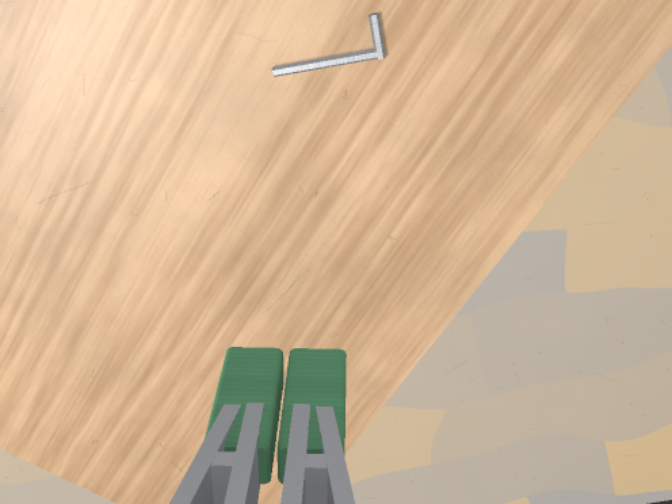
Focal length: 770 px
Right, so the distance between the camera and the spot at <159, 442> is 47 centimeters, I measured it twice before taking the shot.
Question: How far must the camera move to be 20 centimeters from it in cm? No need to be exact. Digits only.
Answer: 27

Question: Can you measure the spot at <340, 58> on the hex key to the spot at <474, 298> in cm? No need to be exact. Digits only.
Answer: 15

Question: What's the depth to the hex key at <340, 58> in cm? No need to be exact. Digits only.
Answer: 36

